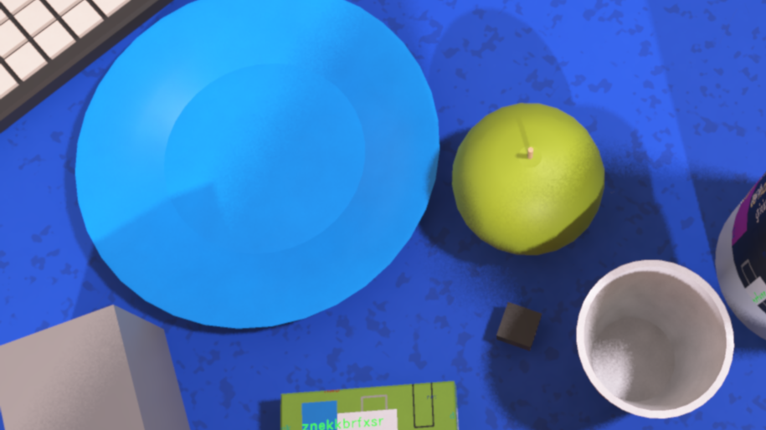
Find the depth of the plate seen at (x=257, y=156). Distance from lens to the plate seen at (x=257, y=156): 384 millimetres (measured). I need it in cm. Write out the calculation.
Depth = 38.4 cm (from the question)
There's nothing to calculate: the depth is 38.4 cm.
